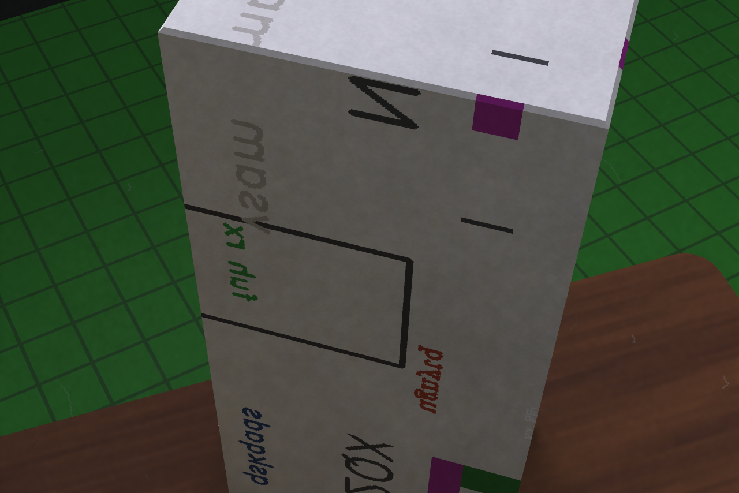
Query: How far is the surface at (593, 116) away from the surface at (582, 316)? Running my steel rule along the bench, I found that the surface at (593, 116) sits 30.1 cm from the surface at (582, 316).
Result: 30.1 cm
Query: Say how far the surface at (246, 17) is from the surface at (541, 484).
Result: ~27.8 cm
